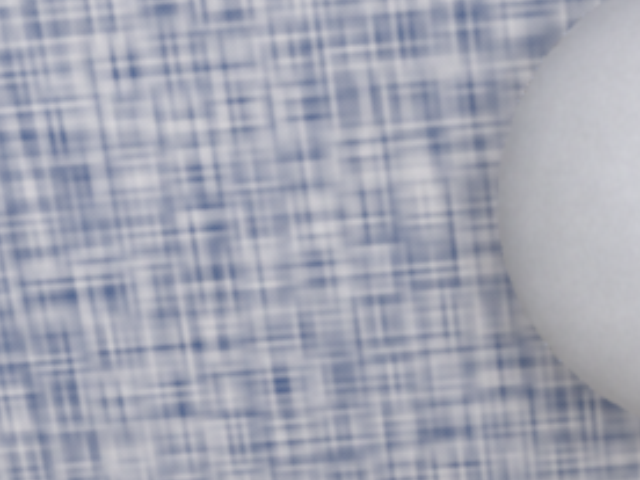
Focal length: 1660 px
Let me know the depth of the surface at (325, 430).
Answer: 28.3 cm
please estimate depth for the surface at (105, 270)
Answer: 28.3 cm
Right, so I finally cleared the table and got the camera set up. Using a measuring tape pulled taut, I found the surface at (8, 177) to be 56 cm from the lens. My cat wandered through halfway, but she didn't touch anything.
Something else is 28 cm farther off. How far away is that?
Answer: 84 cm
